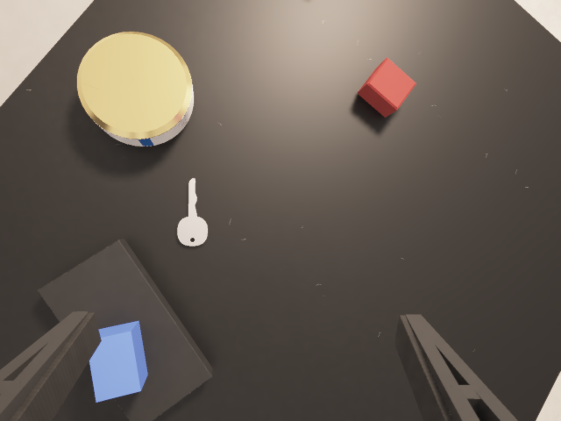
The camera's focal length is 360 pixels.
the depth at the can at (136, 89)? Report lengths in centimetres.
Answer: 27.9 centimeters.
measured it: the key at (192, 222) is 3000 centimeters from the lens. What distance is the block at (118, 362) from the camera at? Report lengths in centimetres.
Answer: 25.3 centimeters.
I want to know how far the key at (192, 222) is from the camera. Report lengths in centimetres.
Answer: Roughly 31.3 centimeters. The 3000 centimeters figure must have the wrong number or unit.
